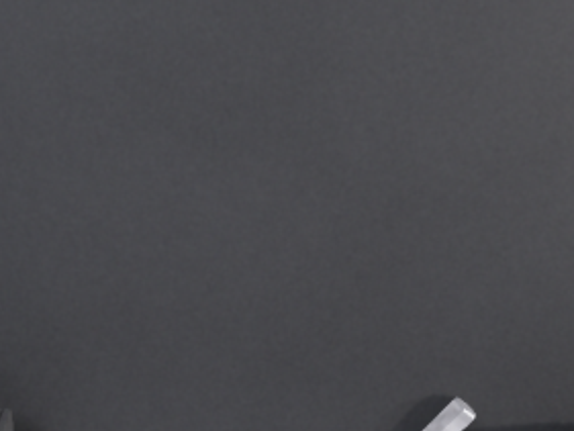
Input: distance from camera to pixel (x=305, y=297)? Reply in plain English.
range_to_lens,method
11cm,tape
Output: In camera coordinates, pixel (x=305, y=297) has a depth of 11cm.
